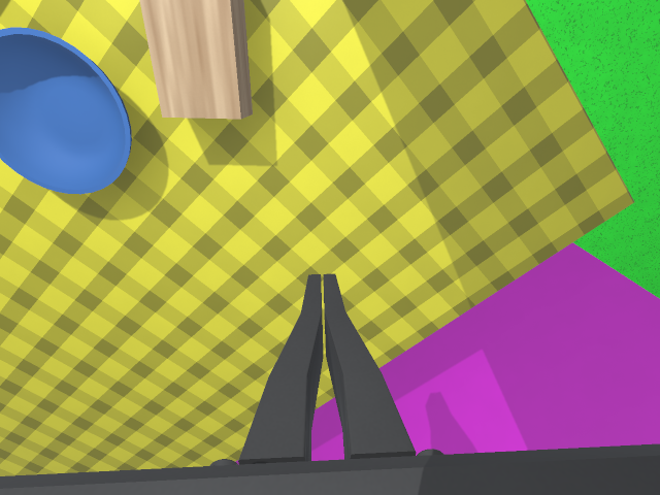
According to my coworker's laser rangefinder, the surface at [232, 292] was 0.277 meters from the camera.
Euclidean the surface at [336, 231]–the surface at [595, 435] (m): 0.337
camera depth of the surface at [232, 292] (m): 0.277
